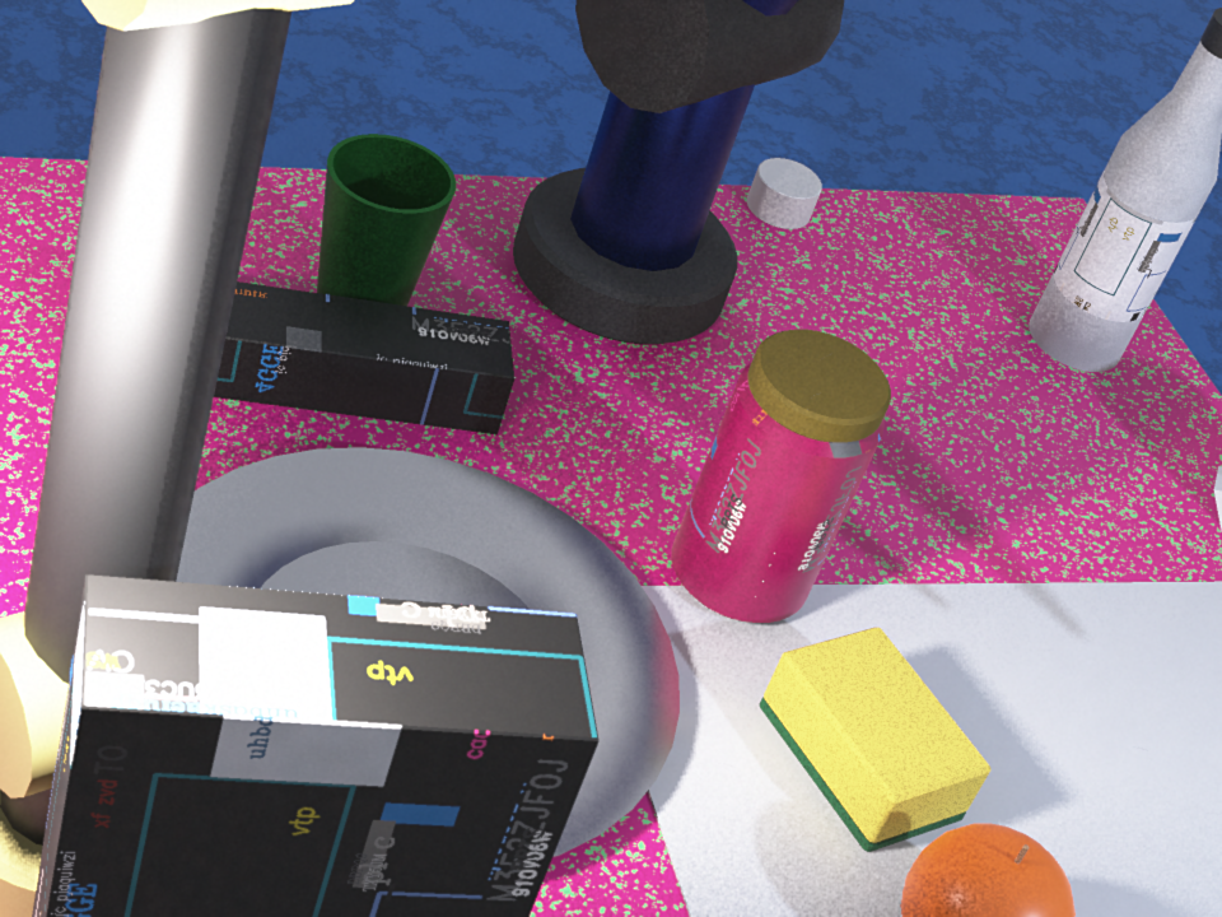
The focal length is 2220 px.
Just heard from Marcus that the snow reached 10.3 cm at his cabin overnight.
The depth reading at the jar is 103.8 cm.
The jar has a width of 7.2 cm.
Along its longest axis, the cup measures 8.8 cm.
